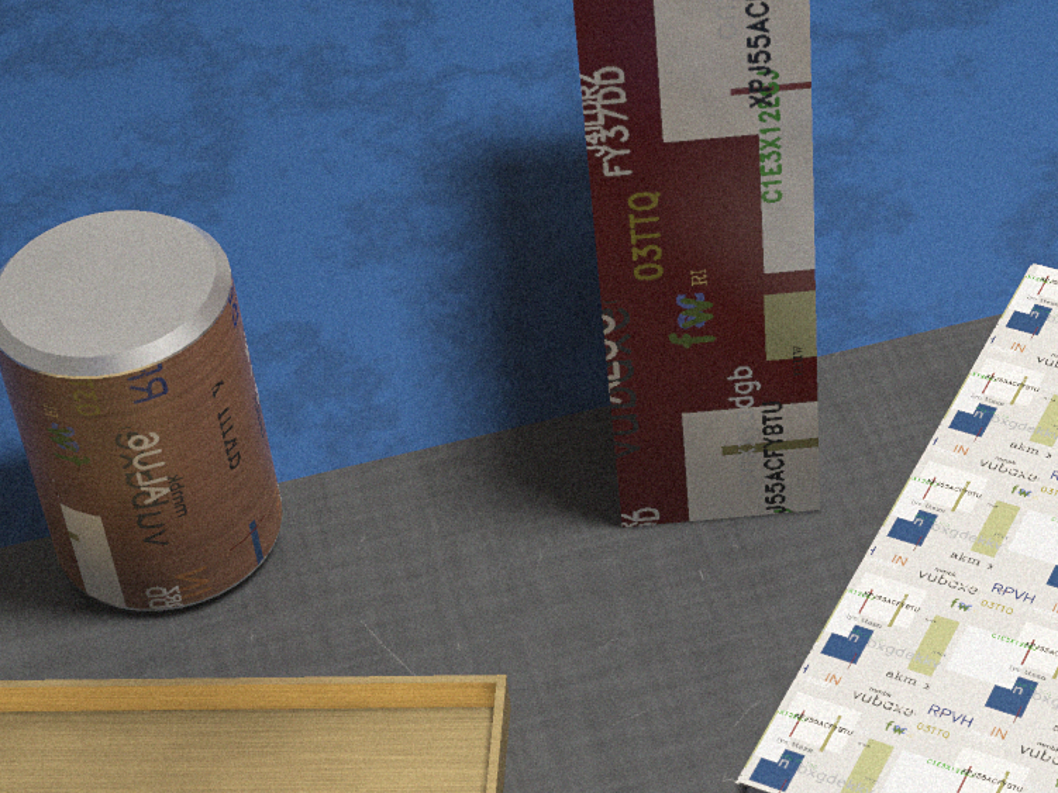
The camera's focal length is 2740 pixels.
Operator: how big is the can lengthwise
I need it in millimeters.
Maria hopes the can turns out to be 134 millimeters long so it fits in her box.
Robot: 126 millimeters or so.
